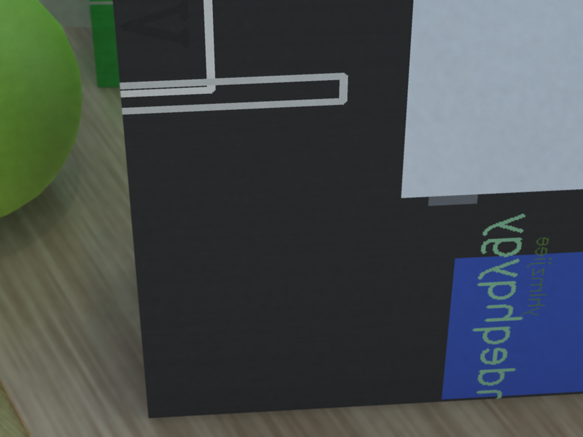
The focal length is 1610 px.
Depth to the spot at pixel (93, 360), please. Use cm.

Around 45.2 centimeters

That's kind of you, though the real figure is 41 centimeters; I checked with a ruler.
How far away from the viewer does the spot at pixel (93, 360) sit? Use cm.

41 centimeters

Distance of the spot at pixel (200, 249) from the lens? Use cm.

Around 35.9 centimeters

